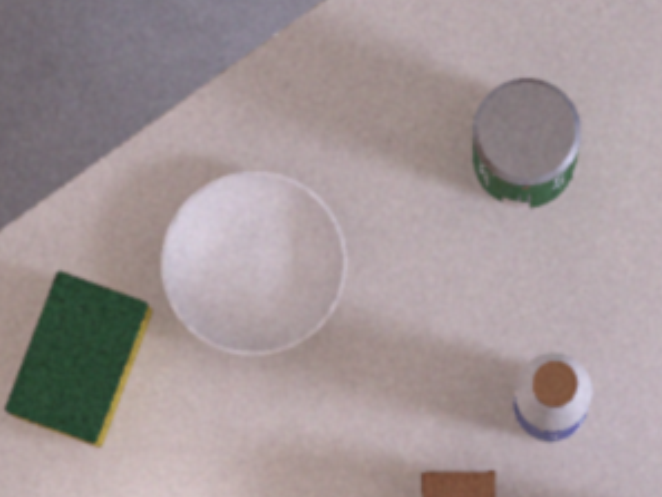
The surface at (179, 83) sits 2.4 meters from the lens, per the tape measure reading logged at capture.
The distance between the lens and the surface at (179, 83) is 2.4 meters.
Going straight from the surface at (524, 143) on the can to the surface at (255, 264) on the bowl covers 0.17 meters.
